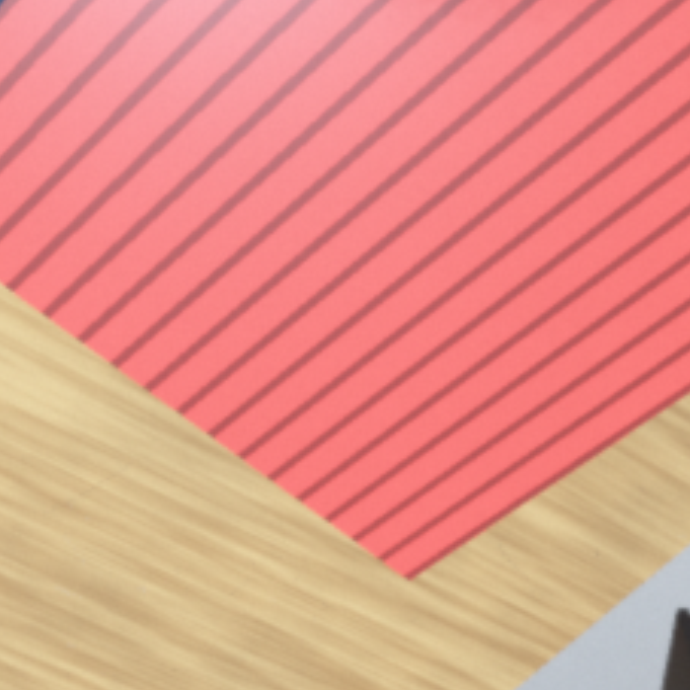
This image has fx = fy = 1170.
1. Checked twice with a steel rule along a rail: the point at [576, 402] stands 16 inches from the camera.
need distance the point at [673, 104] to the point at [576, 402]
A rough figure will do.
4 inches
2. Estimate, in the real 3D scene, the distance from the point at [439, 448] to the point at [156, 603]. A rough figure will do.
5 inches
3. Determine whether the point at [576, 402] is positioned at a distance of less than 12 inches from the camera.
Nope
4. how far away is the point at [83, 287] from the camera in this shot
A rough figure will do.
15 inches
